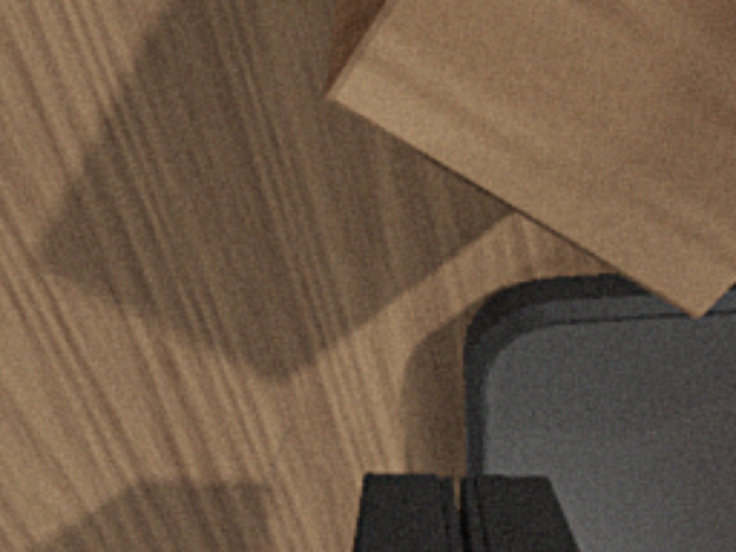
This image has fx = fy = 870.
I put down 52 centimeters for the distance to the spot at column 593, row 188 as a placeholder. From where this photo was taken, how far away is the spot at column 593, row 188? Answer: 5.9 centimeters
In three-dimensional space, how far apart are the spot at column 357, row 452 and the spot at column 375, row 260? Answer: 2.9 centimeters
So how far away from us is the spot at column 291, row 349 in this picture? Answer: 10.6 centimeters
